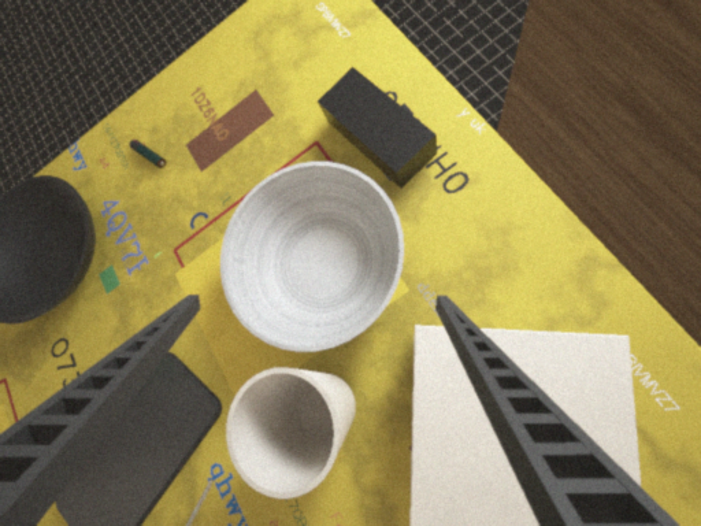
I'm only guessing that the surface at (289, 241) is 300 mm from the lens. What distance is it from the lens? It's 310 mm away.
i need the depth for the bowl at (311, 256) It's about 303 mm away.
